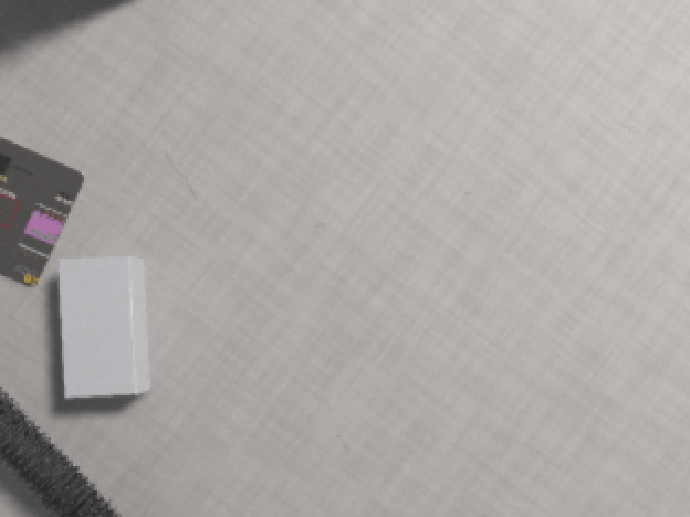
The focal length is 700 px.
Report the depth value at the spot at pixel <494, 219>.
12.2 in
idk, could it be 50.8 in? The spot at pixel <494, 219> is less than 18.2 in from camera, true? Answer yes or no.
yes
